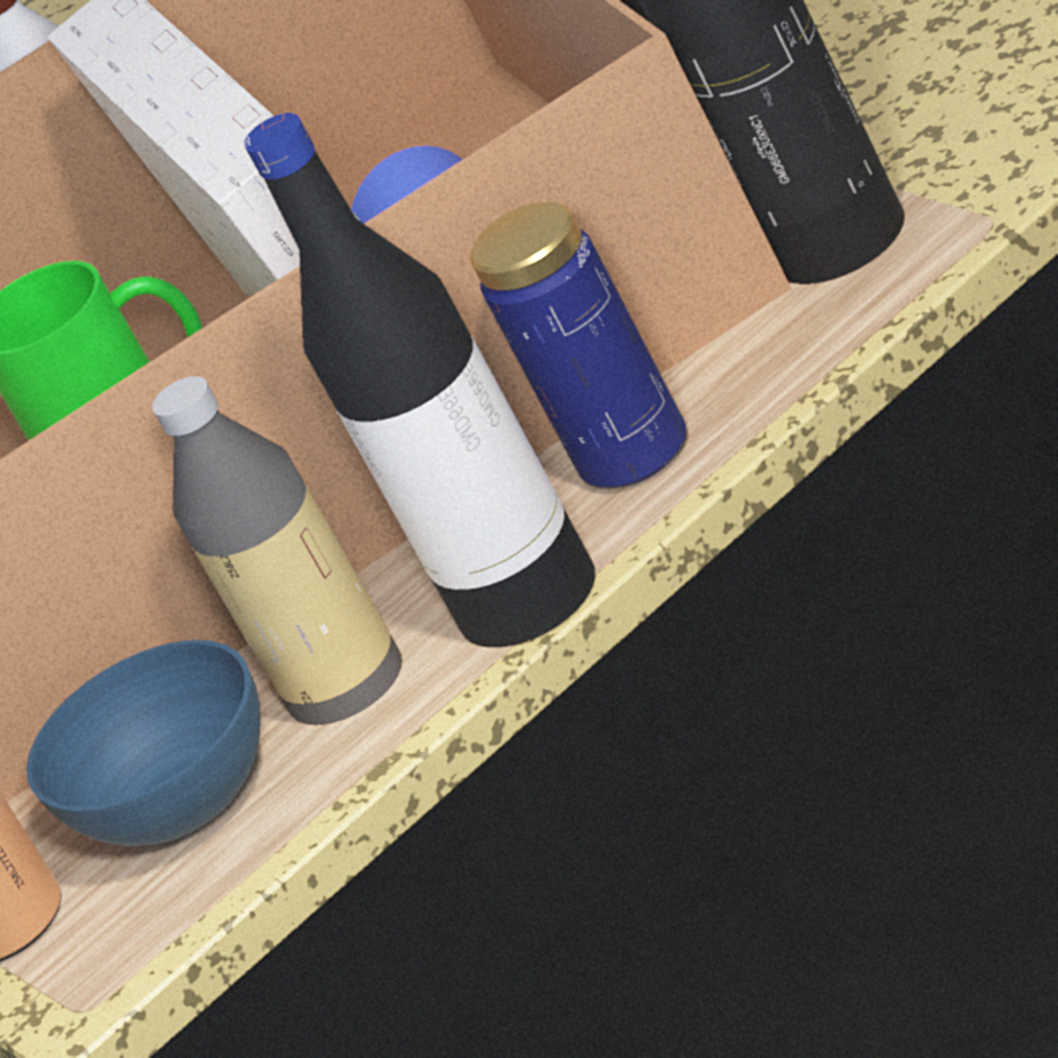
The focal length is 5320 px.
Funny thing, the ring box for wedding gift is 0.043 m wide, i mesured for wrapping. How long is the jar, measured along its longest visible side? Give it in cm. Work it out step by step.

Depth ~ 271.1 cm
Edge pixels: (507, 212), (648, 477)
Size in the image = sqrt((648 - 507)**2 + (477 - 212)**2) = 300 px
Physical size = depth * size in the image / focal length = 271.1 * 300 / 5320 = 15.3 cm
